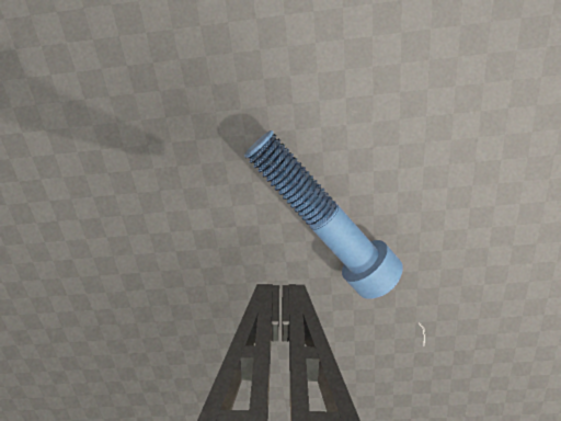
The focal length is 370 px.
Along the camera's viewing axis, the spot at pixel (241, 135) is 158 millimeters out.
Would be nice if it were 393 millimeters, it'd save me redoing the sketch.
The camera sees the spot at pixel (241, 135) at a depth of 158 millimeters.
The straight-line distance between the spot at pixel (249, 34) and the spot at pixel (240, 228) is 85 millimeters.
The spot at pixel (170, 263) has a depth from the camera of 187 millimeters.
